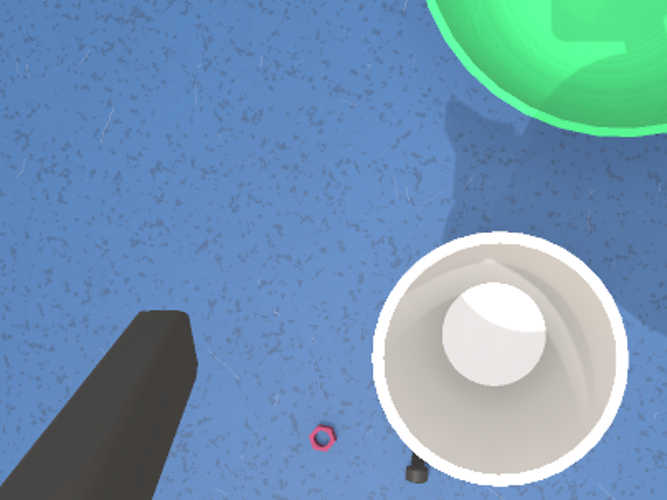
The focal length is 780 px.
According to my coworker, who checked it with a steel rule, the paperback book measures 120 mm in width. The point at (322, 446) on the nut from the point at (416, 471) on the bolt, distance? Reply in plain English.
Going straight from the point at (322, 446) on the nut to the point at (416, 471) on the bolt covers 41 mm.
